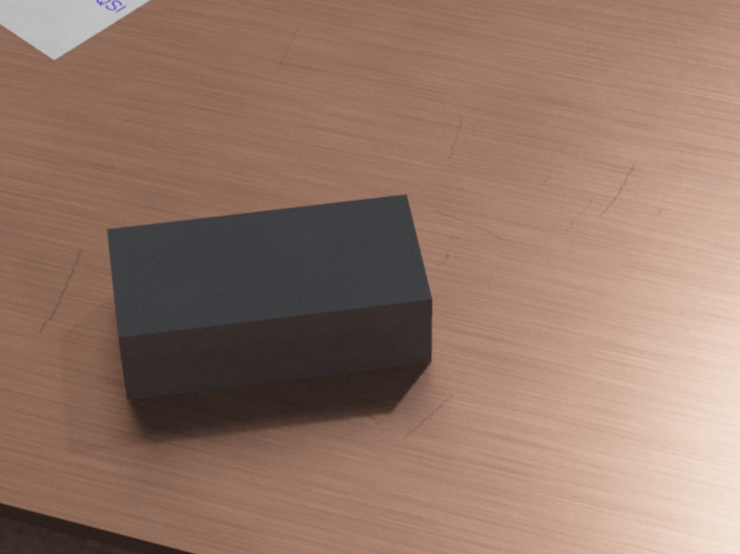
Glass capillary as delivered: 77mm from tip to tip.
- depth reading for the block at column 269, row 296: 475mm.
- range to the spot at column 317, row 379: 485mm.
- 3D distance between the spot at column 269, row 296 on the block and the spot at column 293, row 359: 16mm.
